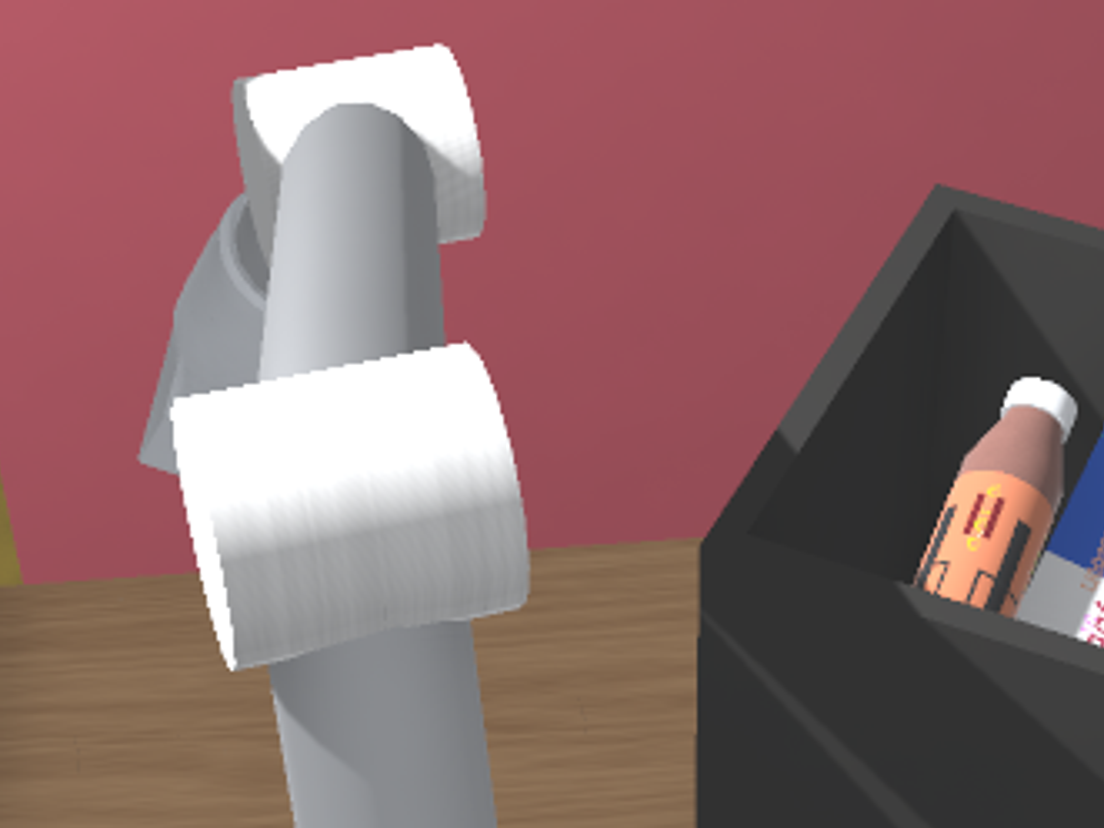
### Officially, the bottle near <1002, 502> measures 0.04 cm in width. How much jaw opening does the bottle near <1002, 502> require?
I think there's been a mix-up: it looks like 0.04 metres, not 0.04 cm.

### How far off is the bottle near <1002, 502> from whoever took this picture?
1.2 metres

